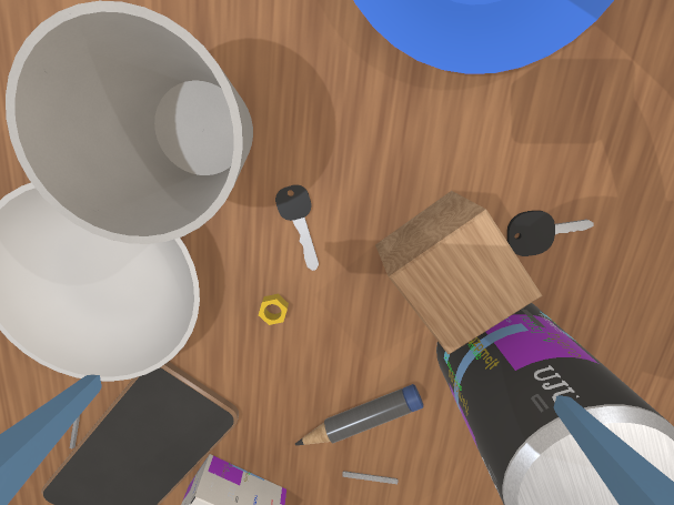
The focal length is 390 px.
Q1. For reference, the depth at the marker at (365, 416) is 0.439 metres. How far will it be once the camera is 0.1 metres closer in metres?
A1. 0.339 metres

